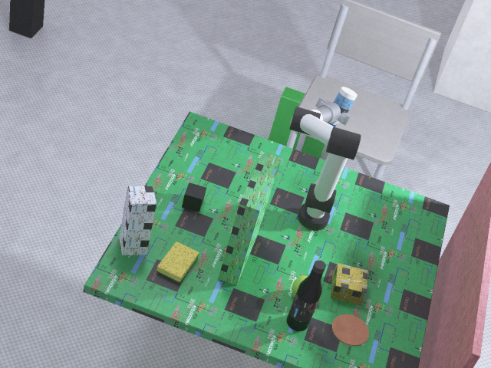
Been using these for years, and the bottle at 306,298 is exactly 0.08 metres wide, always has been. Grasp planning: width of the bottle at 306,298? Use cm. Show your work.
Real size = 8.0 cm, as given
So the width is 8.0 cm.
